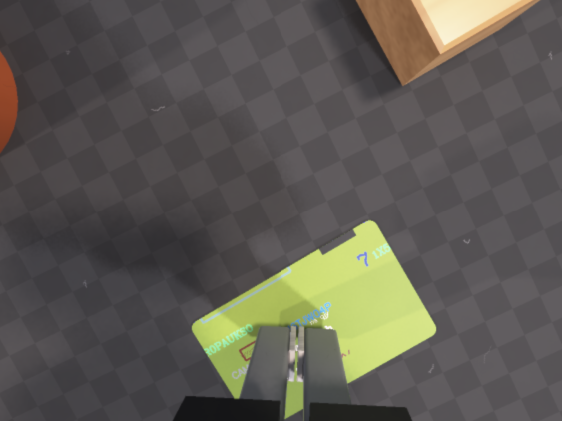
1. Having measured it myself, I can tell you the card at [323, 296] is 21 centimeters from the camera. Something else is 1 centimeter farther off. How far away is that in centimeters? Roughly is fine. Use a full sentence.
Going by the figure you gave, it's 22 centimeters.
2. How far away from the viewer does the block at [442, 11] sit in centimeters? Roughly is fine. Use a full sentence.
Relative to the camera, the block at [442, 11] sits at a depth of 15 centimeters.
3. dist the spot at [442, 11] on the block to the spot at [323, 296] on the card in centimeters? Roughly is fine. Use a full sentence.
Measured point to point, the spot at [442, 11] on the block and the spot at [323, 296] on the card are 14 centimeters apart.
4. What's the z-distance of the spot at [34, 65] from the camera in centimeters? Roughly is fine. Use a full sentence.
Measured from the camera, the spot at [34, 65] is 21 centimeters away.
